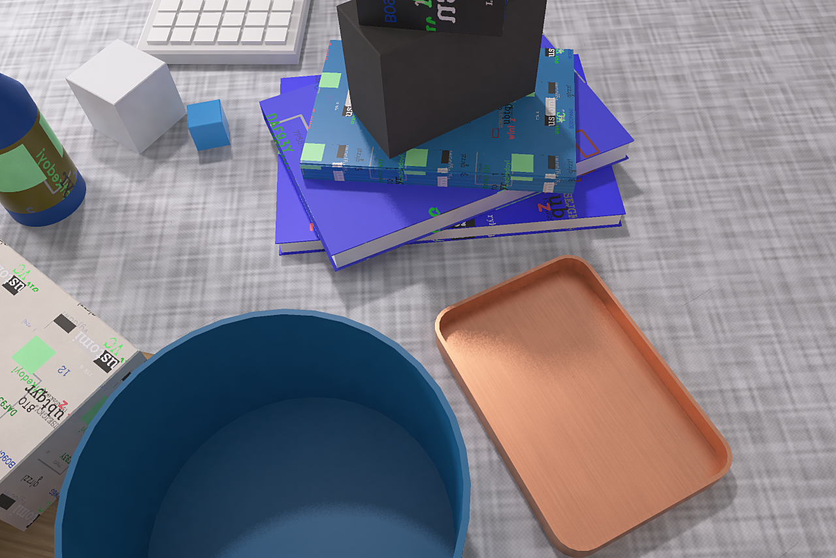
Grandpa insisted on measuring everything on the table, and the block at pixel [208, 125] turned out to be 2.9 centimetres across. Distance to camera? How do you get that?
Physical size = 2.9 cm (from the question)
Opposite edges: (189, 128), (227, 121)
Apparent size = √((227 − 189)² + (128 − 121)²) = 39 px
Focal length ≈ 720 px
Distance from the camera = focal length × physical size / apparent size = 720 × 2.9 / 39 = 53.5 cm
